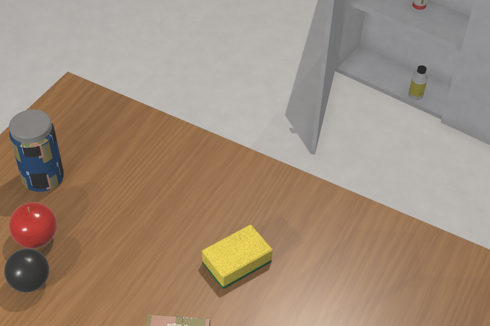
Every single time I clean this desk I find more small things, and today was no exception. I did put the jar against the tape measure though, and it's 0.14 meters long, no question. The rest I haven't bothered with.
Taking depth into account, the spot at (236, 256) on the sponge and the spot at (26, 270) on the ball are 0.31 meters apart.
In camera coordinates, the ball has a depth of 1.19 meters.
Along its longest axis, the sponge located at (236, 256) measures 0.1 meters.
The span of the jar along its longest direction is 0.14 meters.
